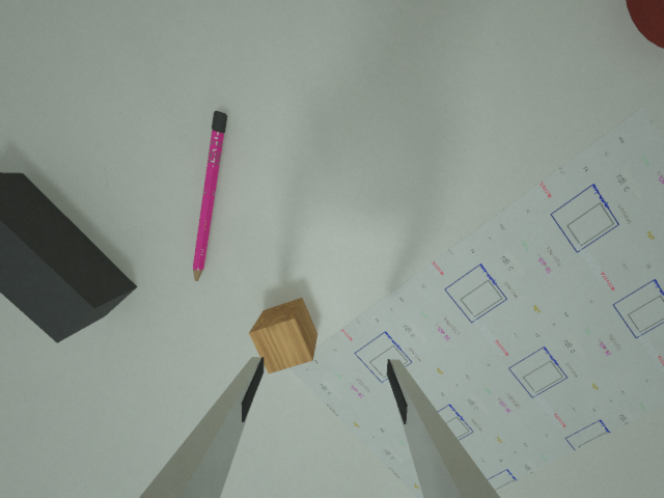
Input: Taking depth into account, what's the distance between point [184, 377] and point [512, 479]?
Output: 0.299 m
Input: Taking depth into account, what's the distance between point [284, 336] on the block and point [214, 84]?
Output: 0.17 m
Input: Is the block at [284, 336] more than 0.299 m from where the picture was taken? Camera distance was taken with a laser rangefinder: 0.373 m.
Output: yes
